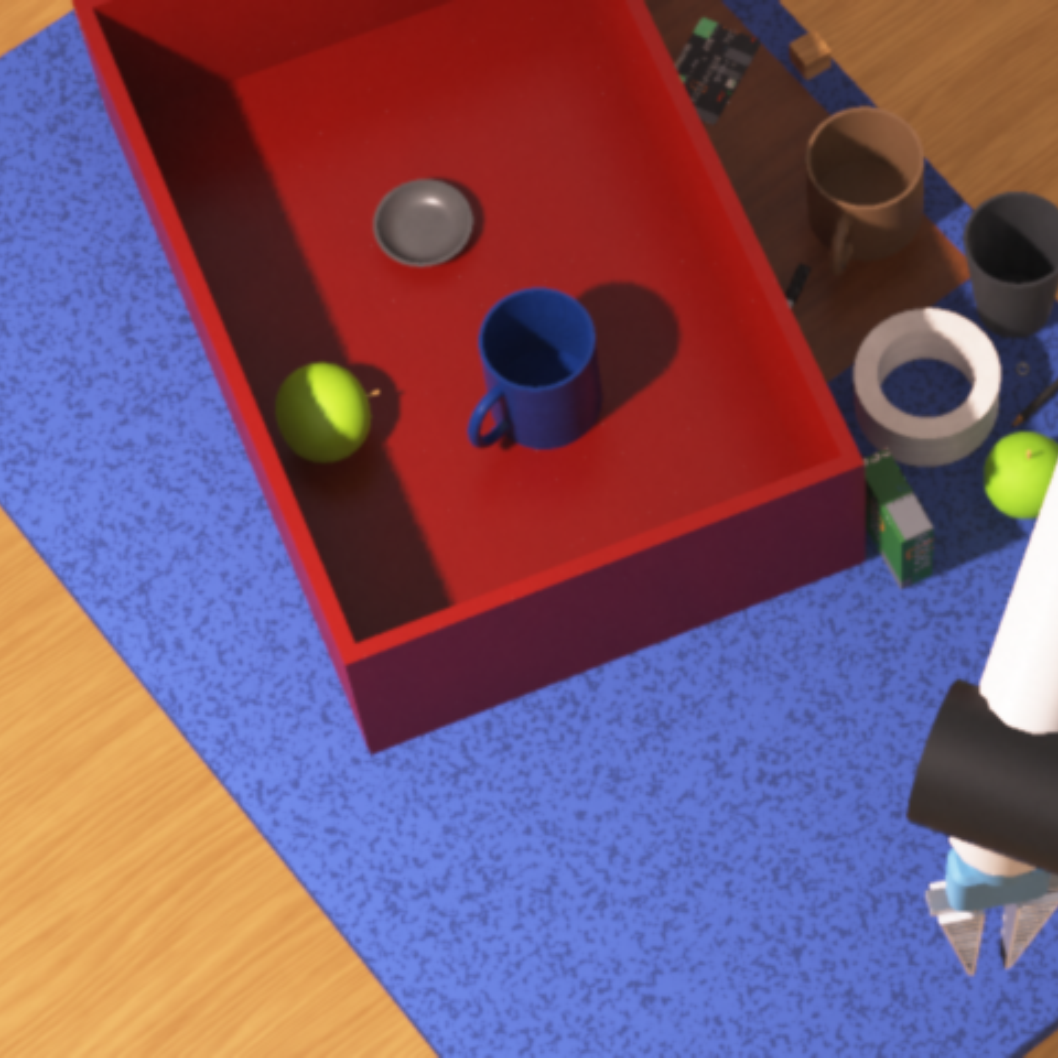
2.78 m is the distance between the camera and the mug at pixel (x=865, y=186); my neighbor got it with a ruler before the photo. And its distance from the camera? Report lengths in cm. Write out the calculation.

Depth = 278.0 cm (as stated)
Answer: 278.0 cm
